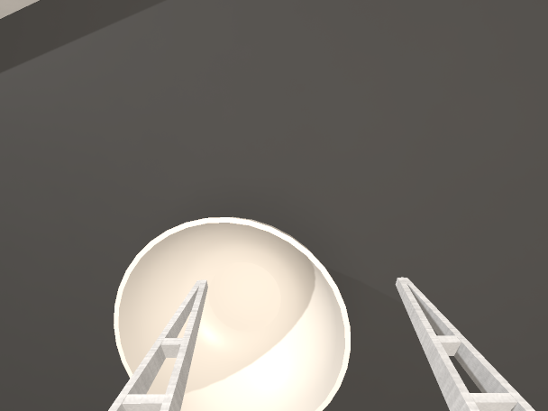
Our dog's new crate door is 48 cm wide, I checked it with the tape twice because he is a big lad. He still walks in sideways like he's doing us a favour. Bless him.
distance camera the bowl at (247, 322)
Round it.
~22 cm
